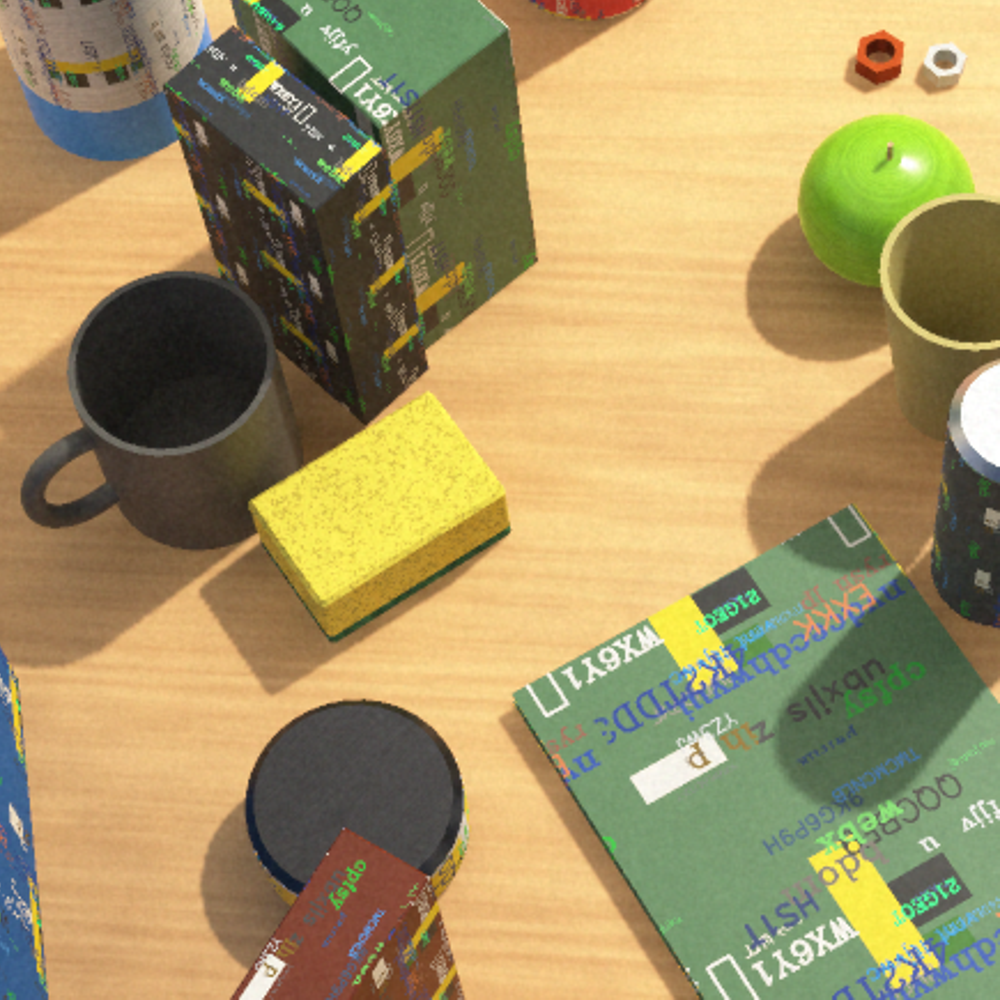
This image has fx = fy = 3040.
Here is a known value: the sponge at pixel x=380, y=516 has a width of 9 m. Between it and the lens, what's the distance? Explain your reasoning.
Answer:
9 m can't be right, so I'll go by the picture.
True span ~ 9.1 cm
Opposite edges: (285, 576), (478, 456)
Span in pixels = sqrt((478 - 285)**2 + (576 - 456)**2) = 227 px
Distance = focal length * true span / span in pixels = 3040 * 9.1 / 227 = 121.9 cm
